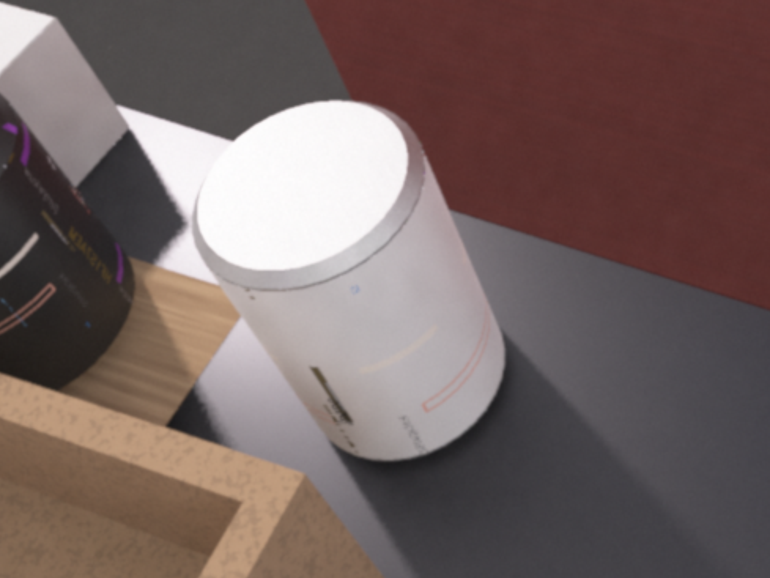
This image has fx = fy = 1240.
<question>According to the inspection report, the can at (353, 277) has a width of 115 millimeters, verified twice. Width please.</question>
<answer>115 millimeters</answer>
